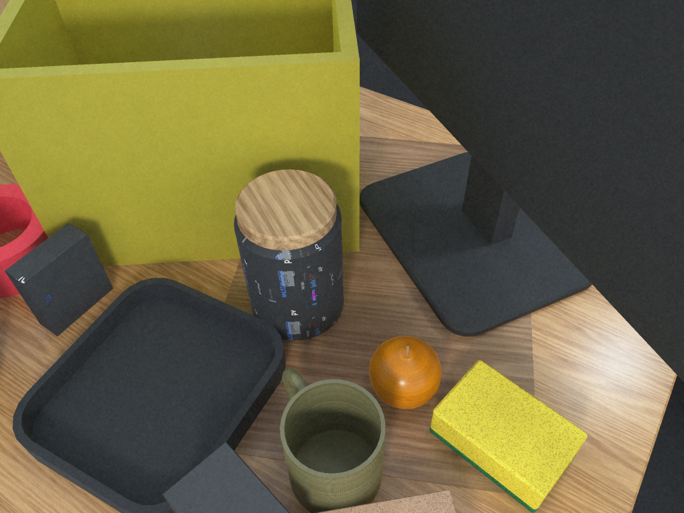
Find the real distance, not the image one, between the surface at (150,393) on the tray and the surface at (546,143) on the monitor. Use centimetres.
I get 38.5 cm.

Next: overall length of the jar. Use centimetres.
I'd say 15.2 cm.

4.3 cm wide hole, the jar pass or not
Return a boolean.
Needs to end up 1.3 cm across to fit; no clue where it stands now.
False

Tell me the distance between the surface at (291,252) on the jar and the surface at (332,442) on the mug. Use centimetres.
Straight line: 15.8 cm.

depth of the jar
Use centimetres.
47.9 cm or so.

